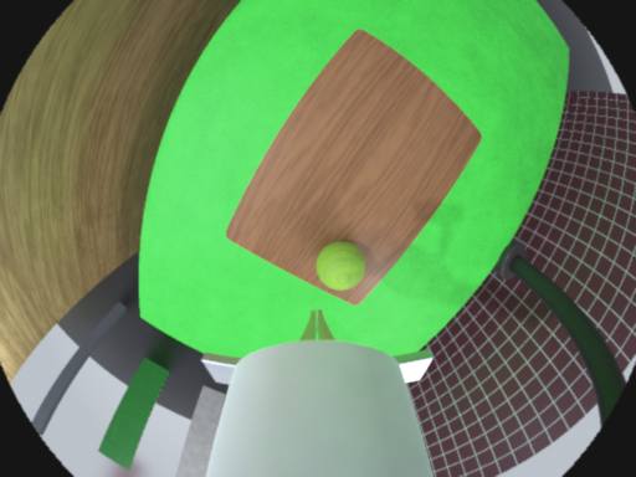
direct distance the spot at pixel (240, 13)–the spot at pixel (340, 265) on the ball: 16 inches
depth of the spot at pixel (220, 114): 9 inches
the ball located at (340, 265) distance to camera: 10 inches
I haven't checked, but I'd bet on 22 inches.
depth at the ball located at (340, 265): 10 inches
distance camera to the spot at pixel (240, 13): 7 inches
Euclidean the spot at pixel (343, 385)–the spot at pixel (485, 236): 16 inches
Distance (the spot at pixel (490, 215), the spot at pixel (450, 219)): 4 inches
